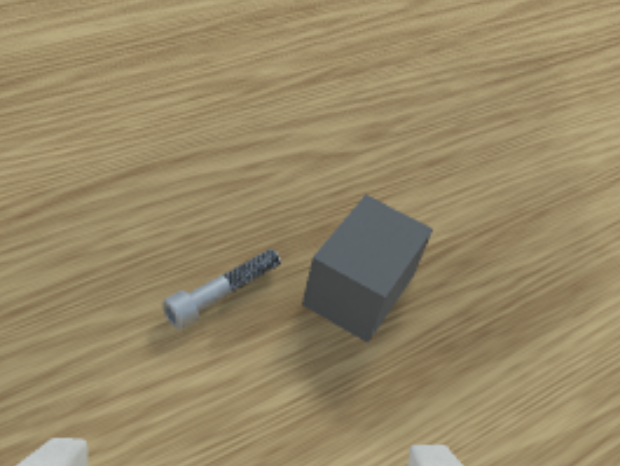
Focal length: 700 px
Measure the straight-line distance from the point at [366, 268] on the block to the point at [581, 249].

11.8 cm.

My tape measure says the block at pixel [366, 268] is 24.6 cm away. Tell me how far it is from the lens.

24.6 cm.

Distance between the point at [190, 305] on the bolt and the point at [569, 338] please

14.8 cm.

